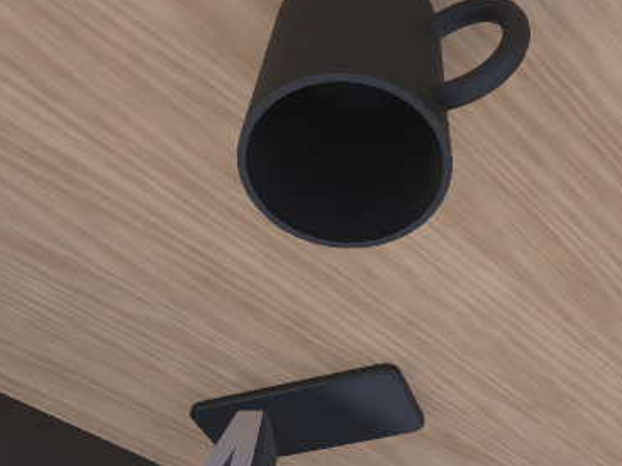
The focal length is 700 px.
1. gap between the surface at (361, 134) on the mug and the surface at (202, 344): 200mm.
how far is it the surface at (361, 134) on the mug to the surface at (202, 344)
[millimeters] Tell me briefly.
200mm
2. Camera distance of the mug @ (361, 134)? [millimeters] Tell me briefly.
304mm.
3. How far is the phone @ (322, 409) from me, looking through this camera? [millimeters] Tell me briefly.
467mm from the camera.
